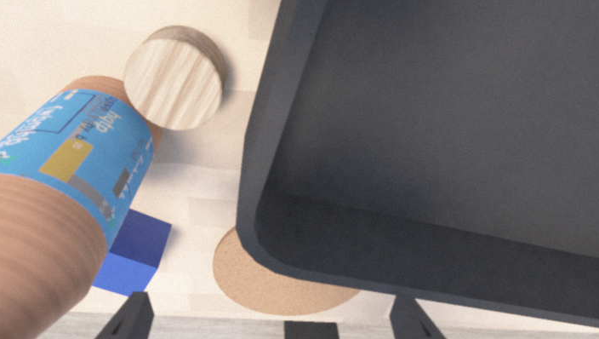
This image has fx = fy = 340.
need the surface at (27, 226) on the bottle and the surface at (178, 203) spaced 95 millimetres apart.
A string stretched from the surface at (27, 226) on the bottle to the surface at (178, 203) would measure 108 millimetres.
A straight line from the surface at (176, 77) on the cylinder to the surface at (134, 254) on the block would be 97 millimetres long.
